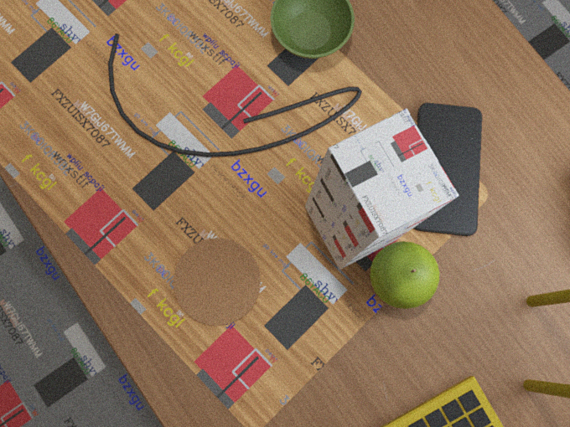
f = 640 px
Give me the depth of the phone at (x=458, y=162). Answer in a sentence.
The camera sees the phone at (x=458, y=162) at a depth of 69.4cm.
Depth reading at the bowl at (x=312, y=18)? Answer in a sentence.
The z-distance from the camera to the bowl at (x=312, y=18) is 72.4cm.
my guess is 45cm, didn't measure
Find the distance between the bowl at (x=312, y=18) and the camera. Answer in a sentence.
The distance from the camera to the bowl at (x=312, y=18) is 72.4cm.
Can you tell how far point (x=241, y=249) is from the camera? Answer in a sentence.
Point (x=241, y=249) has a depth from the camera of 66.8cm.
